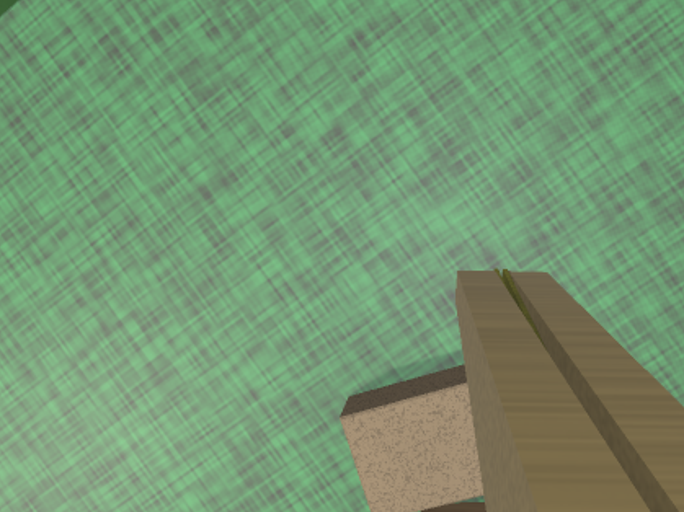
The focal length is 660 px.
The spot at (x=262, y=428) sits 274 millimetres from the camera.
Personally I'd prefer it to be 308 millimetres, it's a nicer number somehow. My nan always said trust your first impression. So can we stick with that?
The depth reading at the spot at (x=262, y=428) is 274 millimetres.
